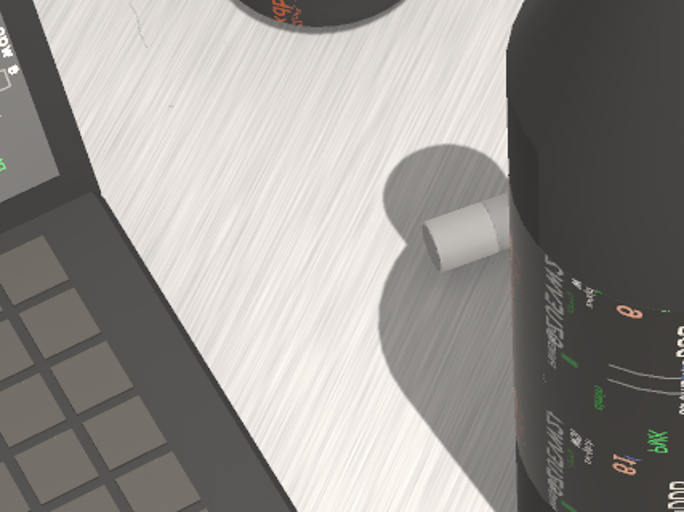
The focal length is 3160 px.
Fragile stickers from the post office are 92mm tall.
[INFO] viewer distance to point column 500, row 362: 828mm
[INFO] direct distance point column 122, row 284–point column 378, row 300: 68mm
